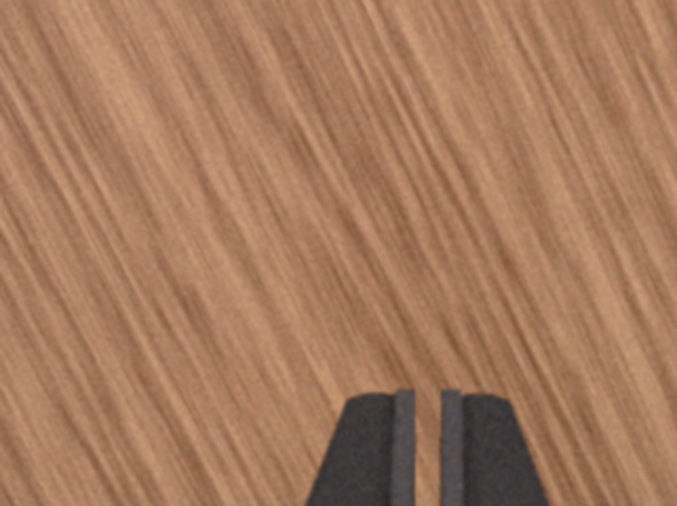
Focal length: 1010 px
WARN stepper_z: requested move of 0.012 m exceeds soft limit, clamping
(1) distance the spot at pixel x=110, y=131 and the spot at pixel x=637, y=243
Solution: Around 0.124 m.
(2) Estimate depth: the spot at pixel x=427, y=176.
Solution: About 0.232 m from the camera.
